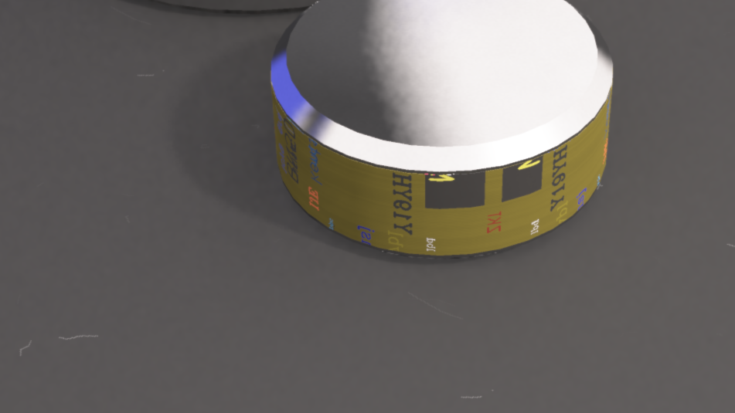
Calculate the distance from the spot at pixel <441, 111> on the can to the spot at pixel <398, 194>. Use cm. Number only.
2.3
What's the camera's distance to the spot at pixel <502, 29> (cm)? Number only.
42.9
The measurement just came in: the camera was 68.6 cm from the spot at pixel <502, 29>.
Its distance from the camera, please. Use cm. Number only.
68.6
